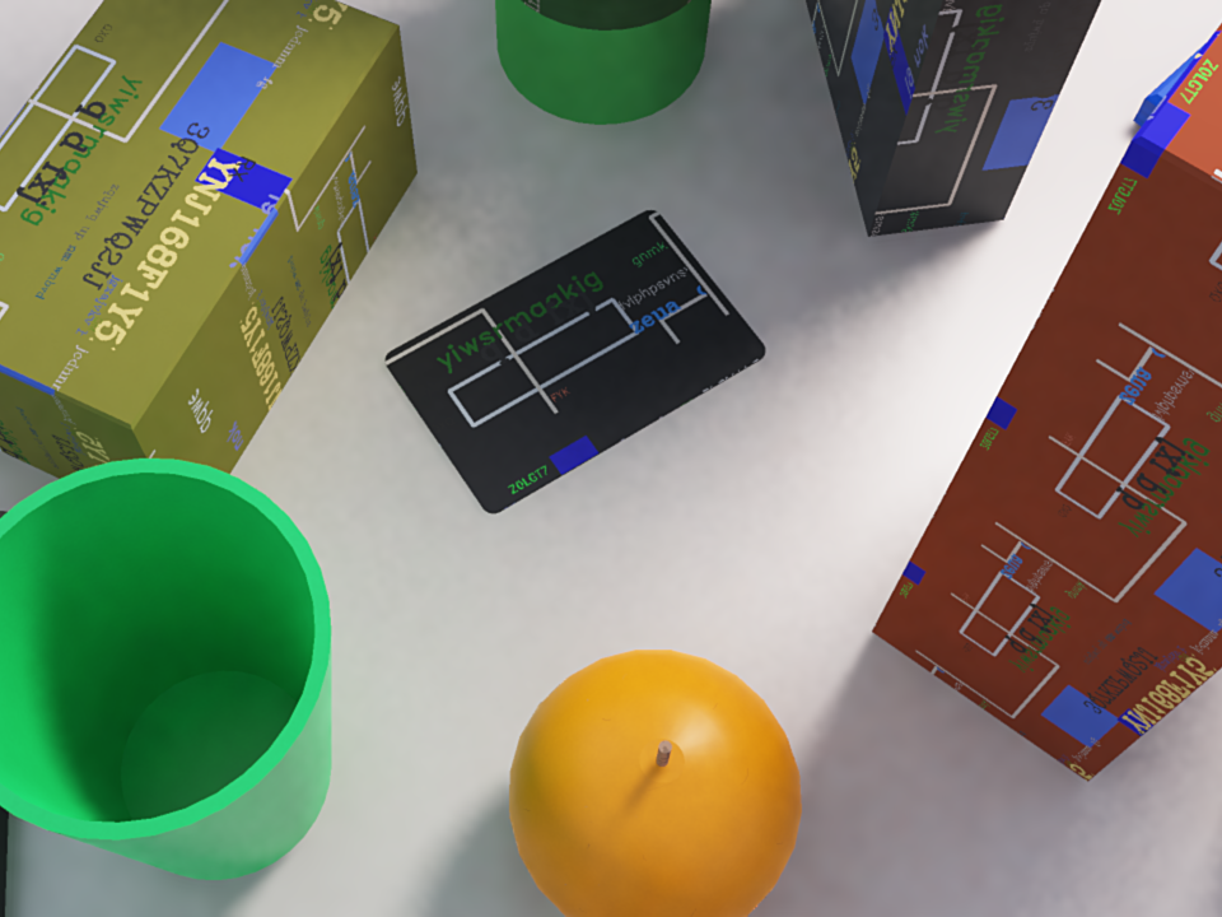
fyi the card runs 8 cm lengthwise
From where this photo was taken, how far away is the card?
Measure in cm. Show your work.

Real span = 8.0 cm (as stated)
Opposite edges: (434, 438), (710, 276)
Apparent span = sqrt((710 - 434)**2 + (438 - 276)**2) = 320 px
Focal length ~ 1660 px
Depth = focal length * real span / apparent span = 1660 * 8.0 / 320 = 41.5 cm
